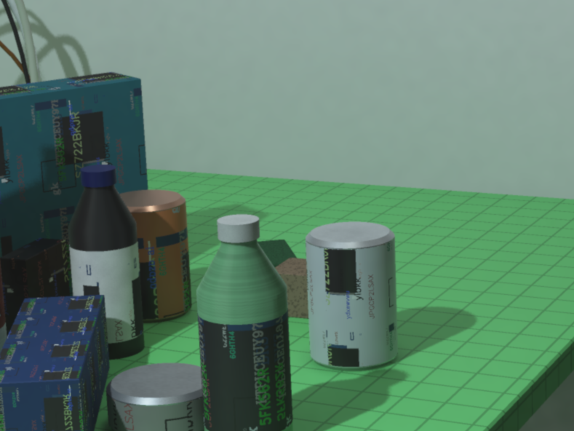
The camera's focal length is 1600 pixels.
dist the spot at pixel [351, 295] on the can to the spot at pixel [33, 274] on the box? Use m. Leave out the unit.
0.304
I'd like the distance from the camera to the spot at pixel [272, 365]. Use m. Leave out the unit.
1.145
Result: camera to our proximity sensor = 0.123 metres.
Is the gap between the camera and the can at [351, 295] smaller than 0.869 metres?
No
